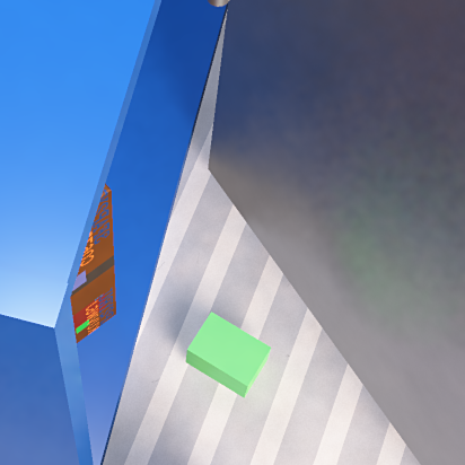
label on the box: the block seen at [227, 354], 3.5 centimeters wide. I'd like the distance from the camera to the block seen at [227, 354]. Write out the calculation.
Actual size ≈ 3.5 cm (given)
Opposite edges: (197, 336), (258, 373)
Apparent size = sqrt((258 - 197)^2 + (373 - 336)^2) = 71 px
Focal length ≈ 1140 px
Distance = focal length * actual size / apparent size = 1140 * 3.5 / 71 = 56.2 cm
